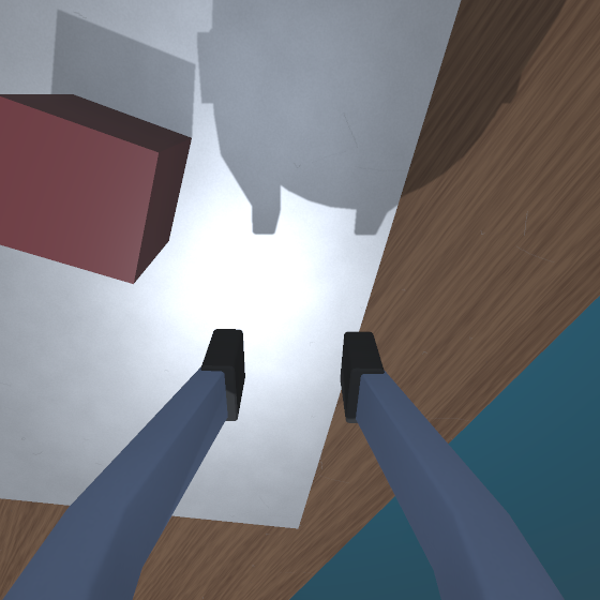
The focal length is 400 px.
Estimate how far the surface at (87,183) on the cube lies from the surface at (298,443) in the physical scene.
about 6.8 inches
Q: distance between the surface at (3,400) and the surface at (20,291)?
about 2.7 inches
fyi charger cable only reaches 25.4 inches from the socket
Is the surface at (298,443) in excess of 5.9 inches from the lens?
yes
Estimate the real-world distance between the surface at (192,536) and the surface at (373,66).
about 11.5 inches
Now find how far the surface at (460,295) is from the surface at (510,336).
about 1.5 inches
